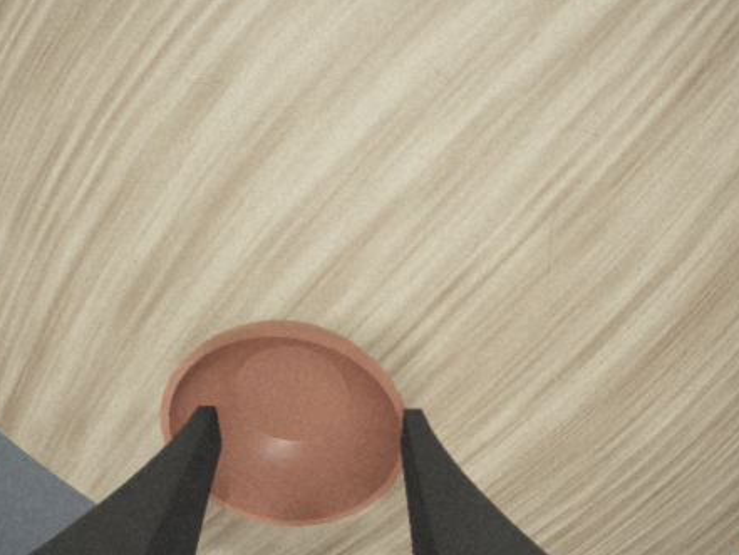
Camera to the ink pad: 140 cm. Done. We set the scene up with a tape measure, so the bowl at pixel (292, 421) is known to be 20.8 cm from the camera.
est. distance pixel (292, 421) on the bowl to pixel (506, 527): 12.4 cm.
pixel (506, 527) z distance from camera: 10.5 cm.
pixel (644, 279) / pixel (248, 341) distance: 17.7 cm.
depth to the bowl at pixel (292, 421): 20.8 cm.
